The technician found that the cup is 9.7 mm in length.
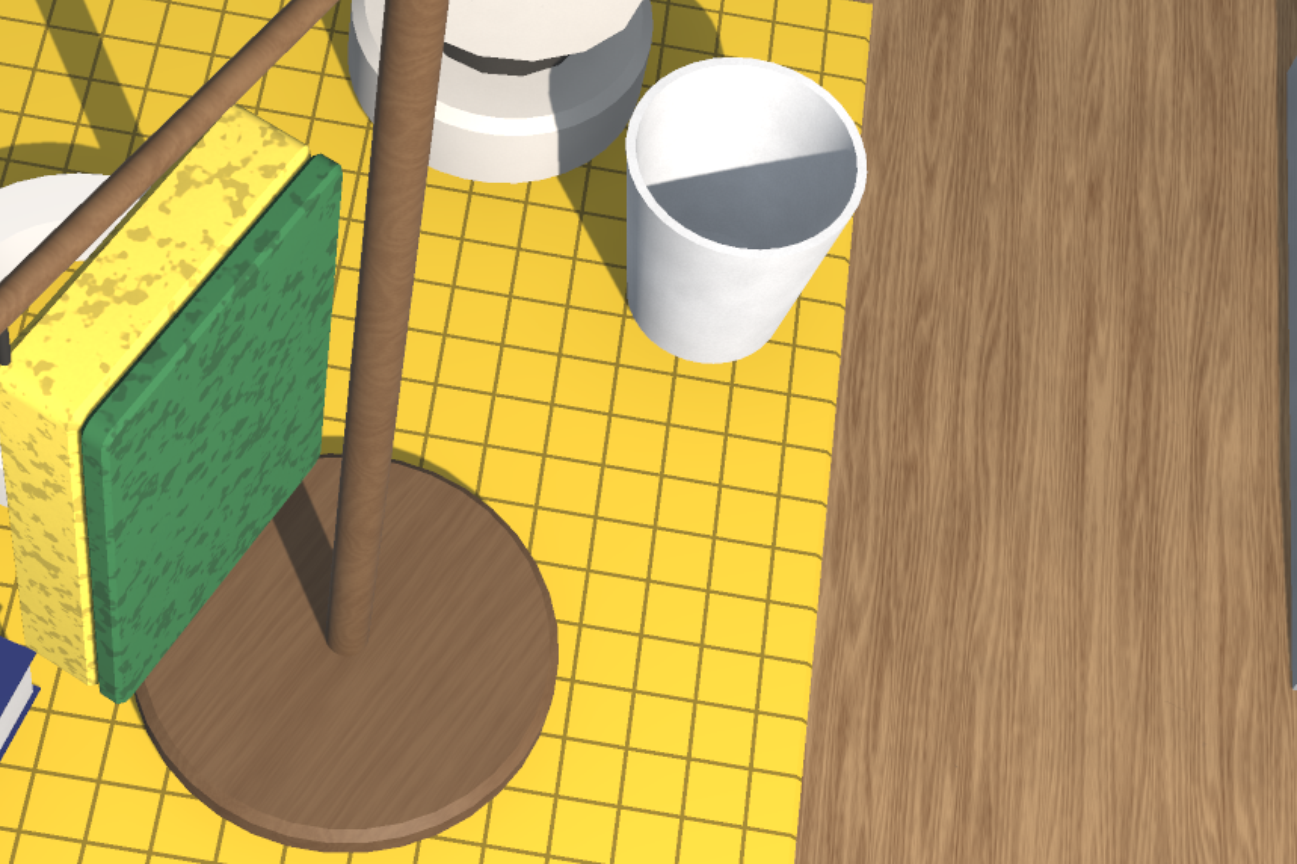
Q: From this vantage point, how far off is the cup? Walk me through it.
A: 9.7 mm can't be right, so I'll go by the picture.
Real span ≈ 9.7 cm
Edge pixels: (746, 58), (746, 355)
Apparent span = 355 - 58 = 297 px
Focal length ≈ 2750 px
Depth = focal length * real span / apparent span = 2750 * 9.7 / 297 = 89.8 cm
